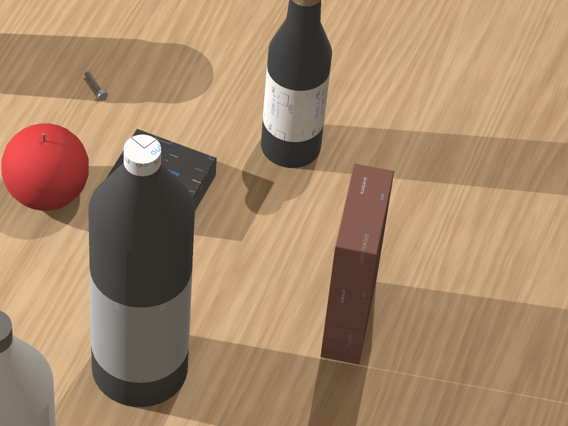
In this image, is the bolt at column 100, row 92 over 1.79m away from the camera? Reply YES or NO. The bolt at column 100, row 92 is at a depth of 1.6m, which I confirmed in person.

NO

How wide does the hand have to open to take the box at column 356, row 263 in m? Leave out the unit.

0.03

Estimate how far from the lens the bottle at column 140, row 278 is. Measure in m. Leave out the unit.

1.32

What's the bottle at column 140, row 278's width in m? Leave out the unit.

0.07

